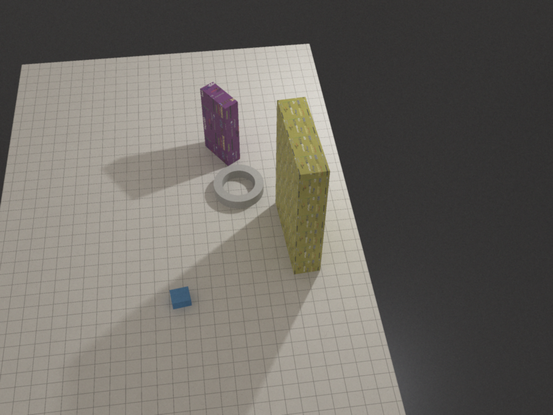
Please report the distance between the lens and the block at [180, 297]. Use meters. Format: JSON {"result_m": 1.44}
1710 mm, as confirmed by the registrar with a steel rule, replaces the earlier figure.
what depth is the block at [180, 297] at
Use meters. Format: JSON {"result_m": 1.71}
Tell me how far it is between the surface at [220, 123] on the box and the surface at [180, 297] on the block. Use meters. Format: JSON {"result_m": 0.49}
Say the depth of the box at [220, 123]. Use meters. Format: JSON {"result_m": 1.92}
